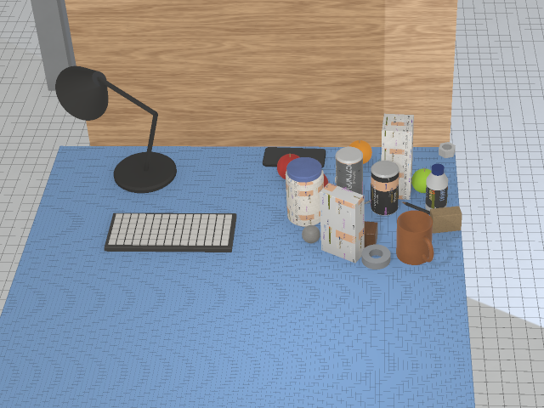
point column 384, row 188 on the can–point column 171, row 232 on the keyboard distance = 0.51m.
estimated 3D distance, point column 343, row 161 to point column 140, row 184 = 0.52m.
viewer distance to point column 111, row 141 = 3.55m.
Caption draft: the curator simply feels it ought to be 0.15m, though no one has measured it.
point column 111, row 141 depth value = 3.55m.
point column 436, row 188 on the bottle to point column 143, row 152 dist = 0.77m.
